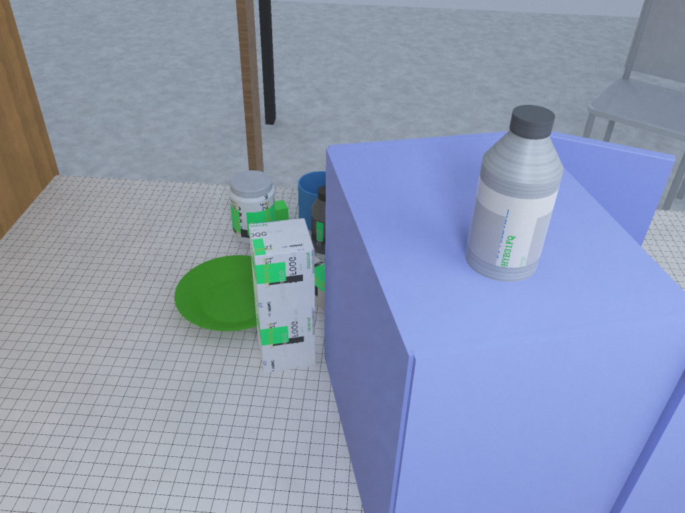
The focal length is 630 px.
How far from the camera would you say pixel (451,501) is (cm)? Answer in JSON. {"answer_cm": 56.9}
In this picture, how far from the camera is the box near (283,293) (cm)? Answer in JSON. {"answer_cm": 77.8}
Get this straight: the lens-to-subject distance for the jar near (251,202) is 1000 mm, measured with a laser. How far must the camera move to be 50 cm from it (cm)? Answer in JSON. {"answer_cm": 50}
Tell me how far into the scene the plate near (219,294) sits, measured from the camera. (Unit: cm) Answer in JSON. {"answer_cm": 94.8}
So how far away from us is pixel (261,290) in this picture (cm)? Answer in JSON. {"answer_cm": 74.4}
